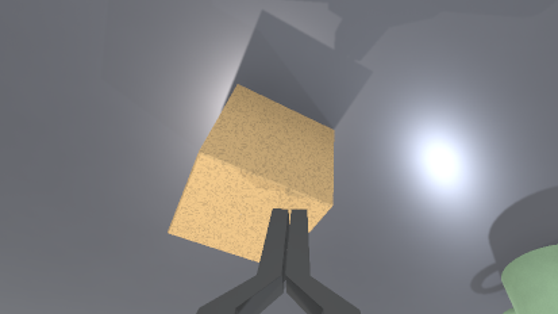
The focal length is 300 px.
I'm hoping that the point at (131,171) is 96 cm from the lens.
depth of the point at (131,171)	25 cm
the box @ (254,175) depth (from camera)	14 cm
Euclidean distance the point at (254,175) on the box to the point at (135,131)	12 cm
